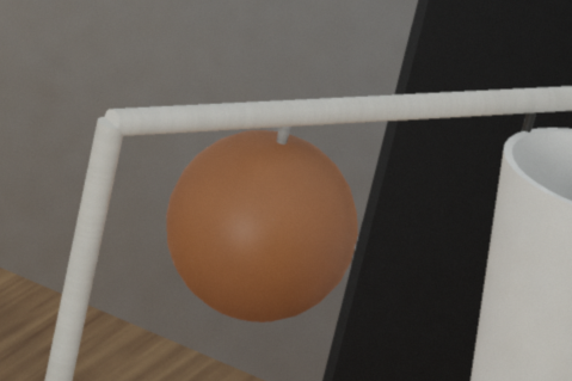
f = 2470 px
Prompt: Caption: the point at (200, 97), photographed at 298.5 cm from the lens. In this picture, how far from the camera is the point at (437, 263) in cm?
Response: 204.1

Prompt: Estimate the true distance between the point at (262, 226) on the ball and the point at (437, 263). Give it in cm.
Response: 122.7

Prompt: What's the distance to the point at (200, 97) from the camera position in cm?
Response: 298.5

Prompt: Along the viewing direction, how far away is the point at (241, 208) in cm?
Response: 82.3

